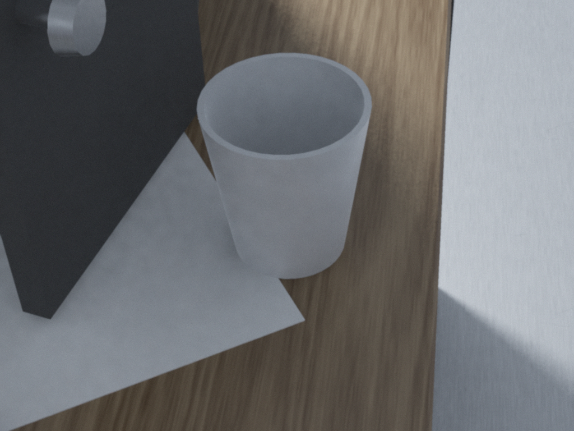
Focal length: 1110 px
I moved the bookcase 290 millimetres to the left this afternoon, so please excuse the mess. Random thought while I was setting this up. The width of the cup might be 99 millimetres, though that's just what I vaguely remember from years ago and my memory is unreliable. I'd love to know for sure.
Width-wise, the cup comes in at 65 millimetres.
